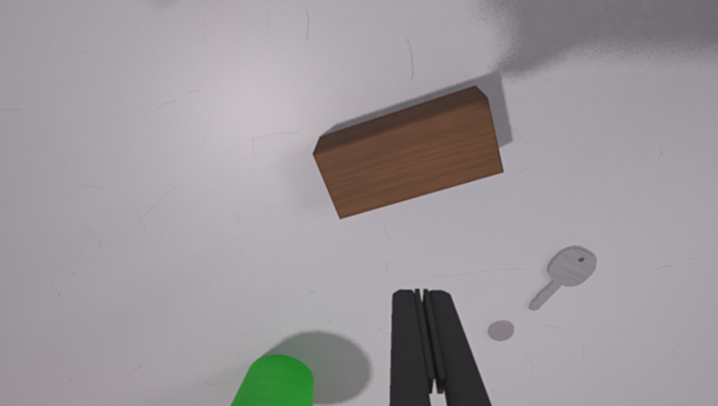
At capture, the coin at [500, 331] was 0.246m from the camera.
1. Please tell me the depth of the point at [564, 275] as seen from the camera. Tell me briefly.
0.225m from the camera.
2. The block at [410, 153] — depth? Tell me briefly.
0.175m.
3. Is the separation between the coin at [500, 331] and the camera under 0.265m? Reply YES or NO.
YES
